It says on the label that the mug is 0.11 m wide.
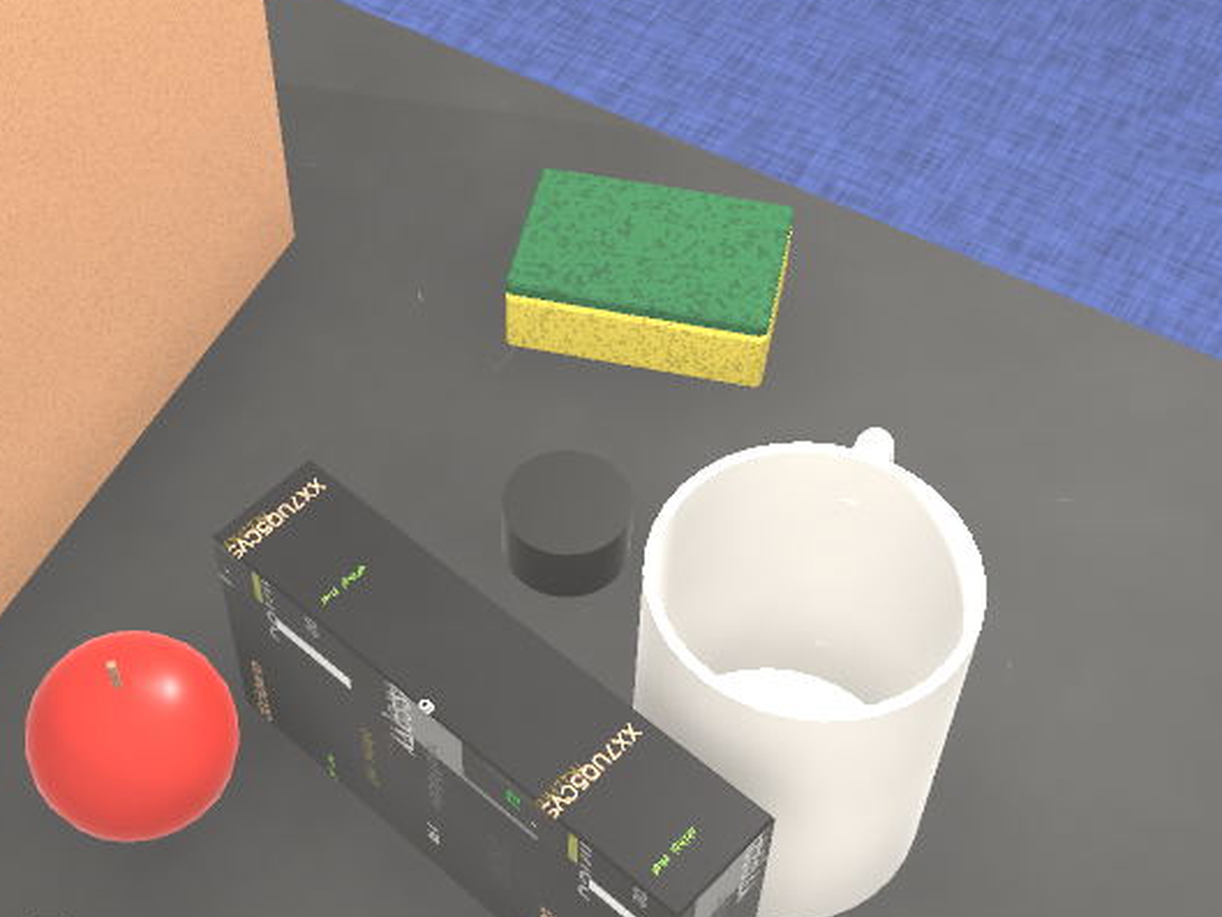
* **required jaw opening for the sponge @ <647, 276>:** 0.078 m.
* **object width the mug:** 0.11 m.
